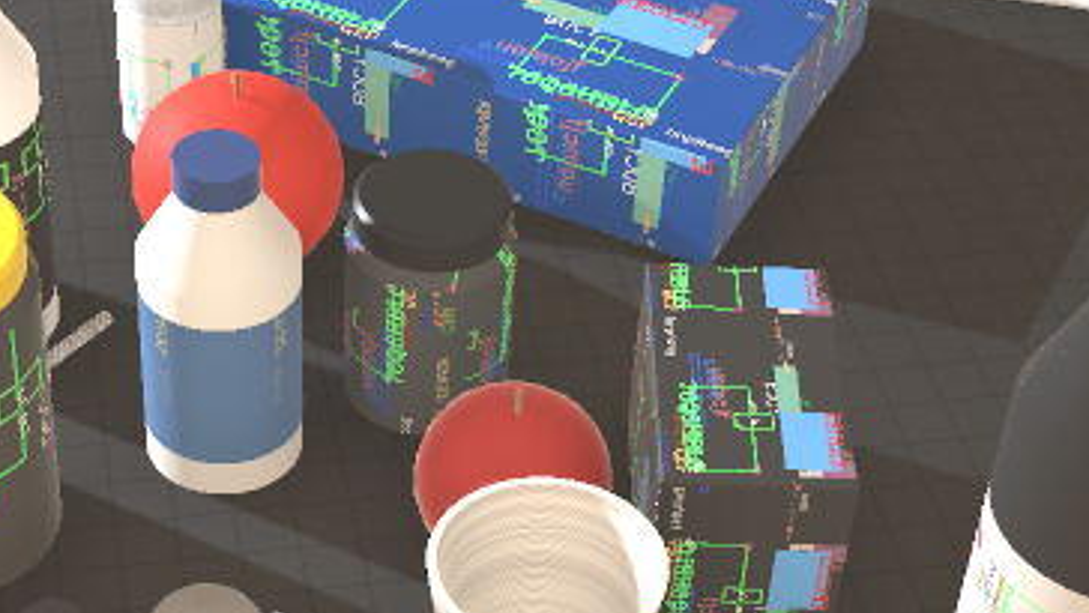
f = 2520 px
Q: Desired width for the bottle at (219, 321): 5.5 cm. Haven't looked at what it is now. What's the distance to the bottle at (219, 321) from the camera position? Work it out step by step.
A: True size ≈ 5.5 cm
Edges: (139, 310), (300, 310)
Size in pixels = 300 - 139 = 161 px
Depth = focal length · true size / size in pixels = 2520 · 5.5 / 161 = 86.1 cm
